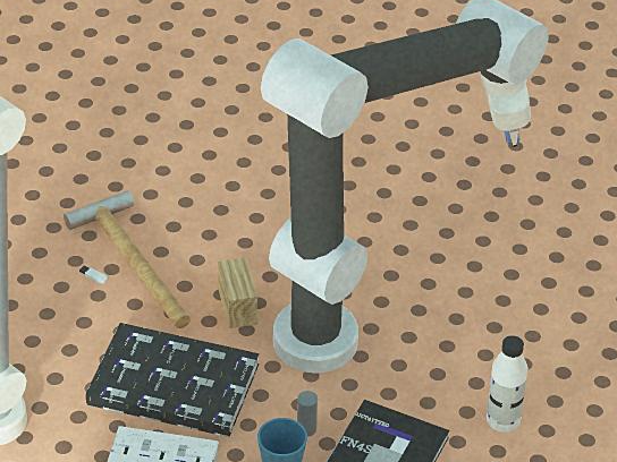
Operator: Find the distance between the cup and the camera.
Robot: About 303cm
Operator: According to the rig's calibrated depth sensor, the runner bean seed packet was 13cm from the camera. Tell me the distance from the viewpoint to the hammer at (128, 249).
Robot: About 330cm
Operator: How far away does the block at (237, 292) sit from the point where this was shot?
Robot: About 319cm
